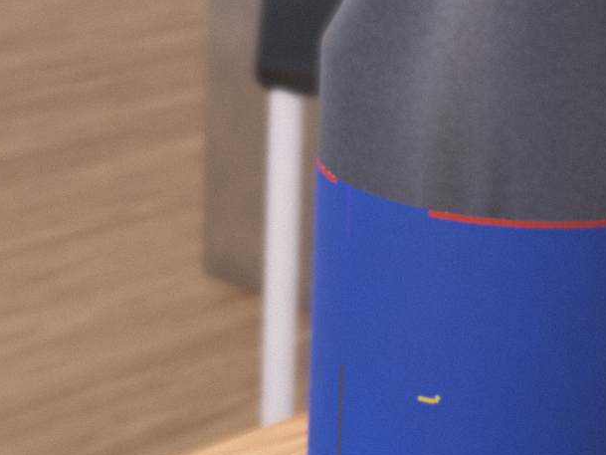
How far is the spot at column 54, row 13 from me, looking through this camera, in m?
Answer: Somewhere near 4.342 meters.
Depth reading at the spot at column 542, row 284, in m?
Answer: 0.35 meters from the camera.
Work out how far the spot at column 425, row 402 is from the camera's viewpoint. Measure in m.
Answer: Approximately 0.359 meters.
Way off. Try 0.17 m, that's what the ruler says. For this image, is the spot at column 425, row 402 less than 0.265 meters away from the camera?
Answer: Yes.
